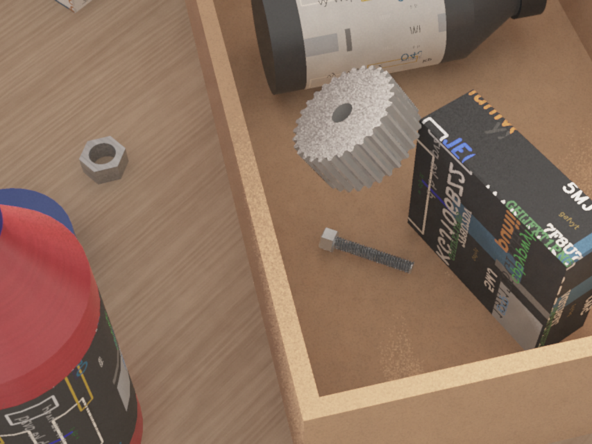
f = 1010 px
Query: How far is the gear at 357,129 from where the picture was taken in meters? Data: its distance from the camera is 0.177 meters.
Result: 0.177 meters
